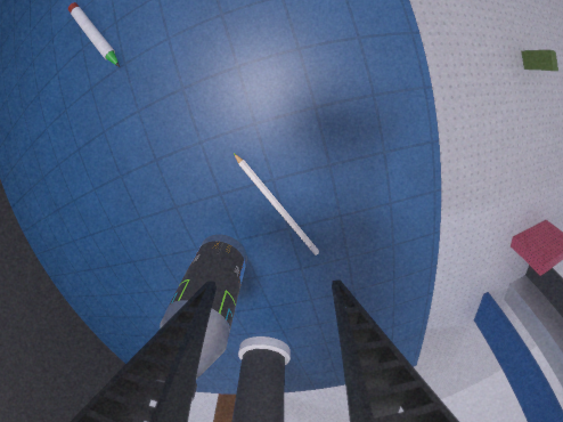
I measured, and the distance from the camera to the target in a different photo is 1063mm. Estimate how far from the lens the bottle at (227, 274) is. It's 227mm away.
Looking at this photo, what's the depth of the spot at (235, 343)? It's about 378mm away.
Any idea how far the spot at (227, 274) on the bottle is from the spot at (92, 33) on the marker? About 314mm, straight-line.
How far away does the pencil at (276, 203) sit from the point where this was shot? Its depth is about 250mm.
